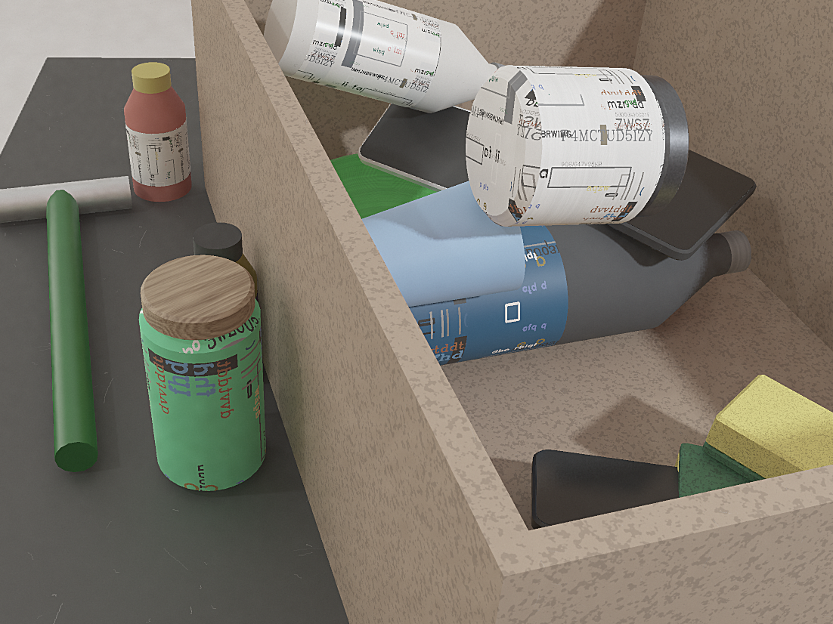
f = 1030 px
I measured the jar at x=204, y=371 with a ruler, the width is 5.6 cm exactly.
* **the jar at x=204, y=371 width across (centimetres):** 5.6
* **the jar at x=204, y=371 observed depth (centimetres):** 48
